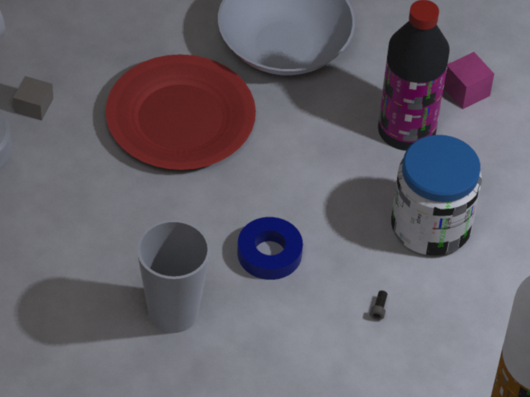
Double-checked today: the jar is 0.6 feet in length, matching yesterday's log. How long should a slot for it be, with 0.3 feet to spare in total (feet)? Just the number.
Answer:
0.9
